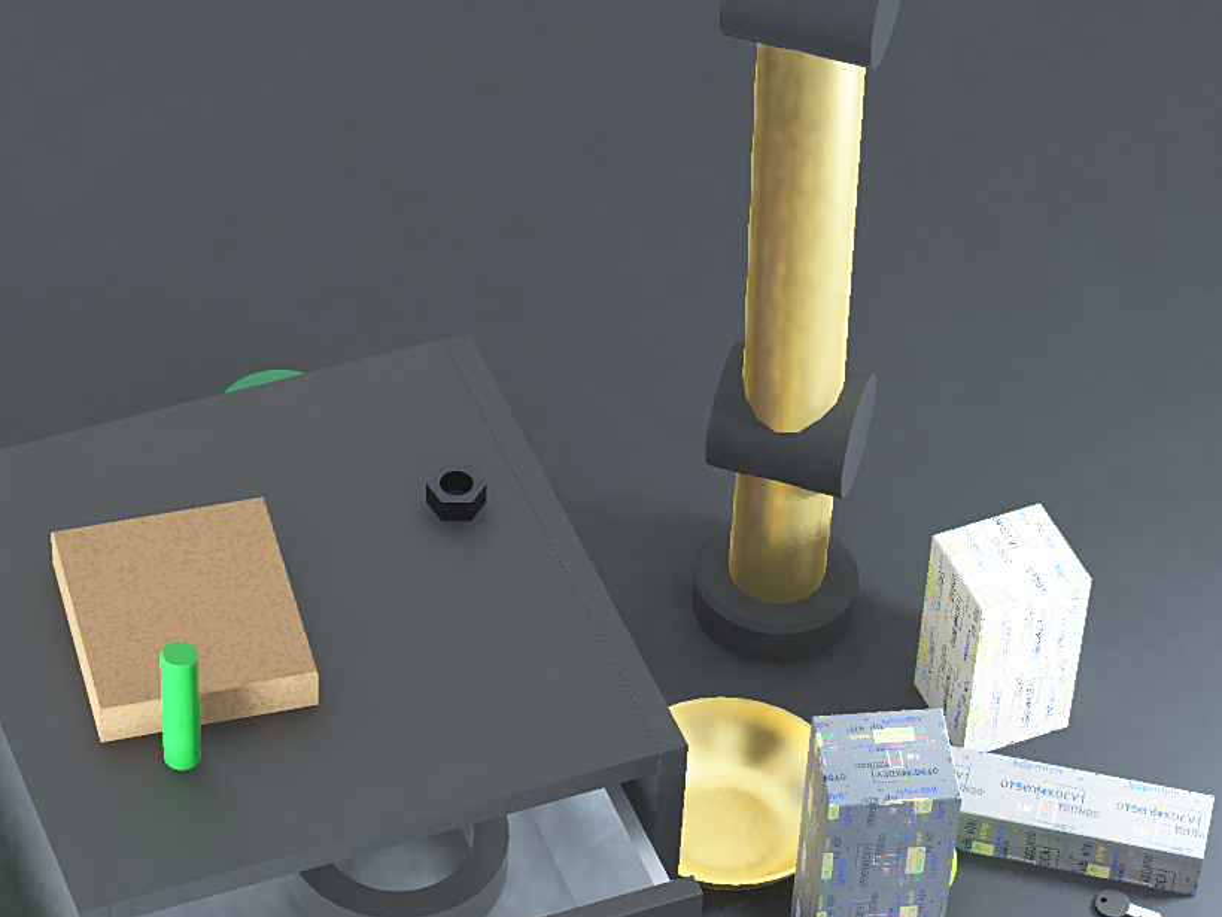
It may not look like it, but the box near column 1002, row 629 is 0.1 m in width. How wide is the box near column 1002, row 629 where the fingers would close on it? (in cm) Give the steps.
Real size = 10.0 cm, as given
Answer: 10.0 cm
